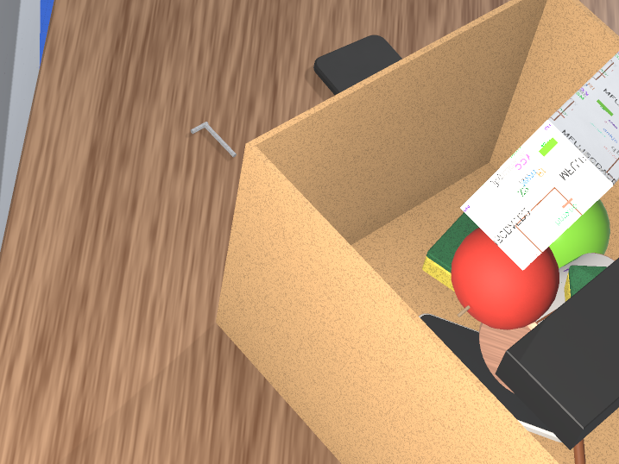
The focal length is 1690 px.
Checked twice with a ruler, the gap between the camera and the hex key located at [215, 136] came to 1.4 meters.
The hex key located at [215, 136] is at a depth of 1.4 meters.
